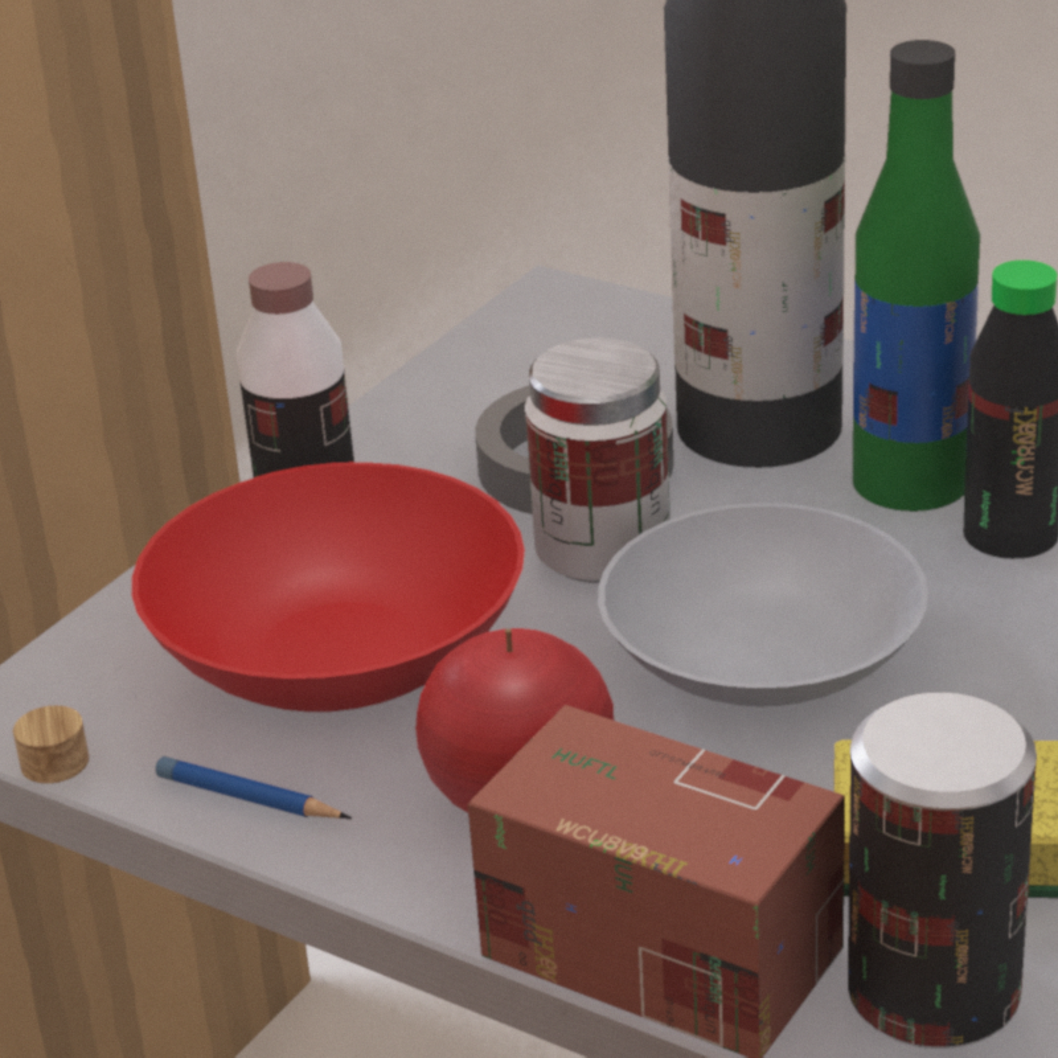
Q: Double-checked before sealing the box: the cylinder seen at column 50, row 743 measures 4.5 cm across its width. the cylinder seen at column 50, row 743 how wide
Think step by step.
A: True size = 4.5 cm, as given
There's nothing to calculate: the width is 4.5 cm.
